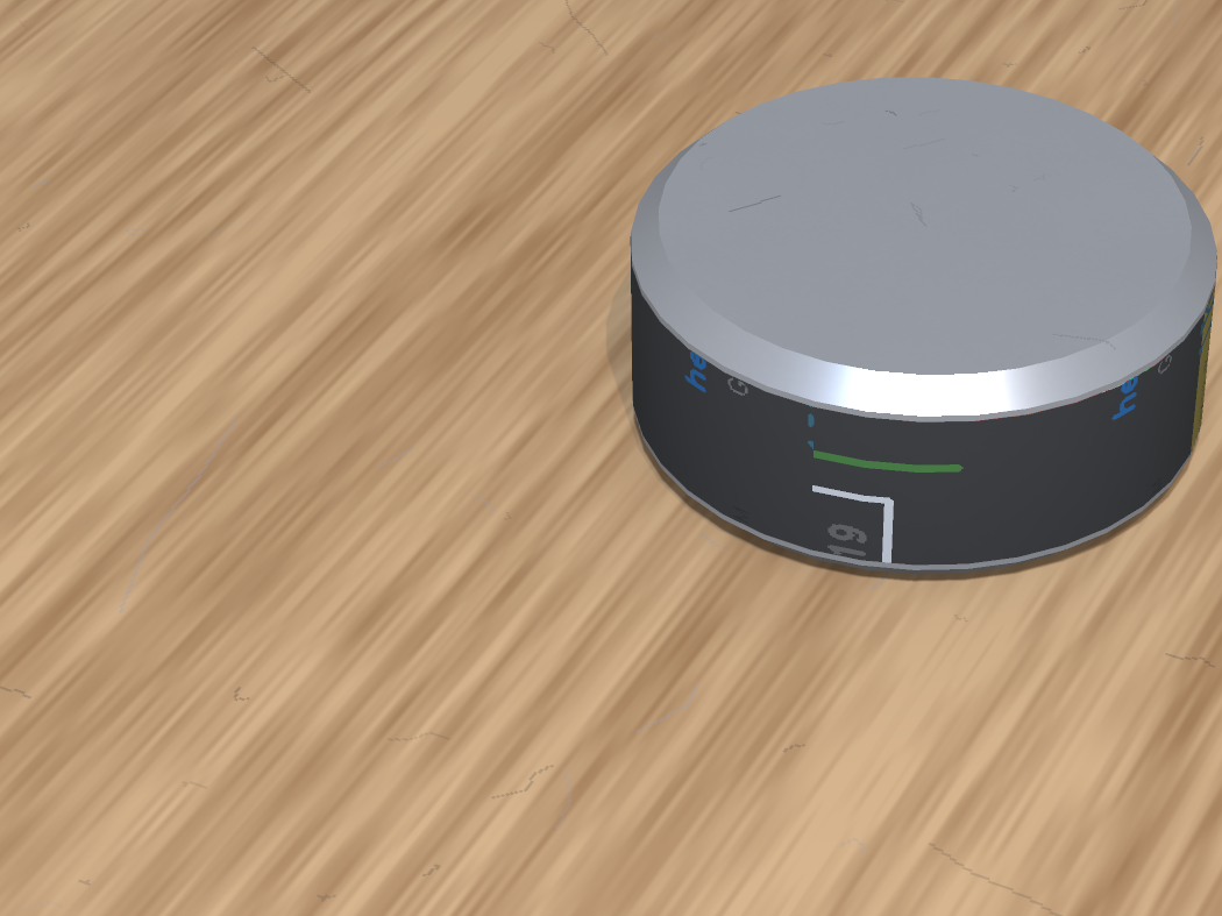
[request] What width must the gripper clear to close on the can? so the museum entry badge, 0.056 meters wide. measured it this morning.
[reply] 0.082 meters
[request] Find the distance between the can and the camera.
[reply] 0.529 meters
